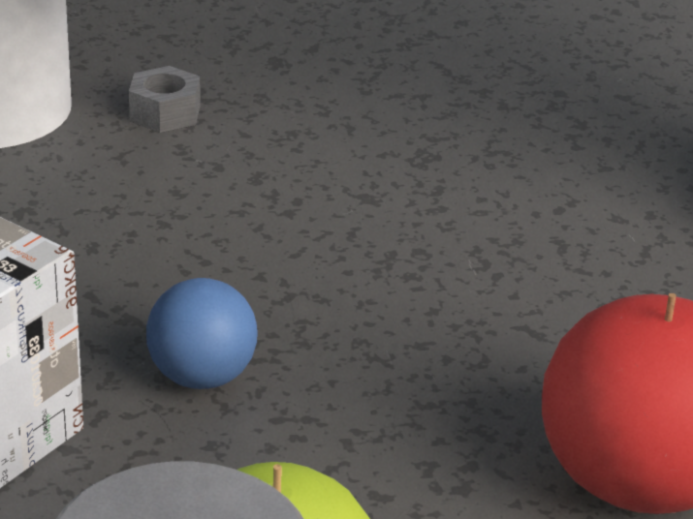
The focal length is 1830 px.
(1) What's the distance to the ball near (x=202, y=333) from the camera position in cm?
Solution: about 68.2 cm
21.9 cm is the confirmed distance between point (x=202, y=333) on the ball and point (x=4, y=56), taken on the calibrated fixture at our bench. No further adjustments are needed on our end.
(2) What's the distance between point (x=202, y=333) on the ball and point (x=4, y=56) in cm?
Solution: 21.9 cm
